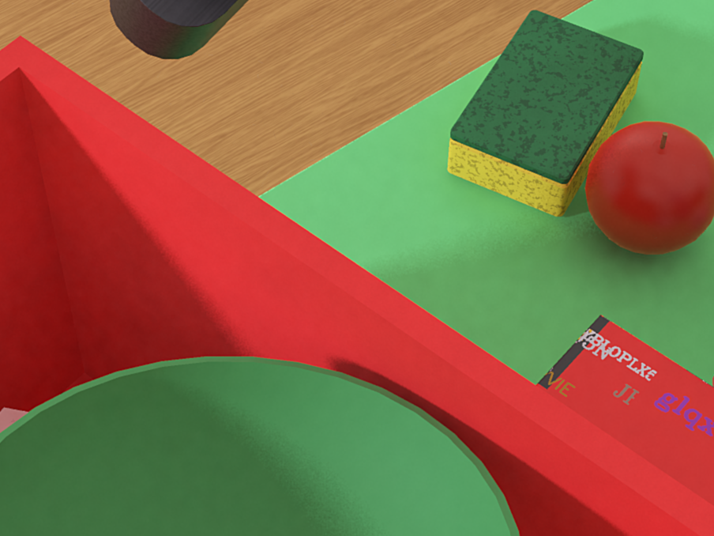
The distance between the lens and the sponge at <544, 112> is 920 mm.
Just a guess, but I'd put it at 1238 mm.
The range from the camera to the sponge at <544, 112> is 920 mm.
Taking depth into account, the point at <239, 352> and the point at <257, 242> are 88 mm apart.
